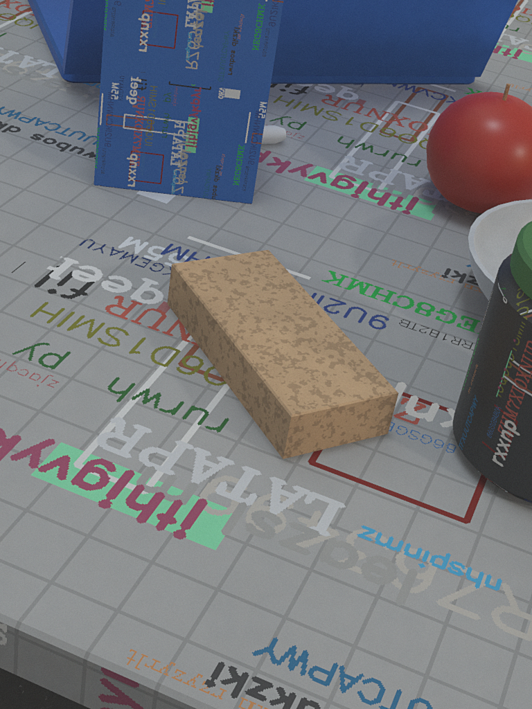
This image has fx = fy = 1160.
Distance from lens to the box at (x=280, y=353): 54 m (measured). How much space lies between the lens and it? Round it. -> I think there's been a mix-up: it looks like 54 cm, not 54 m.
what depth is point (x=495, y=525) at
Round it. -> ~51 cm
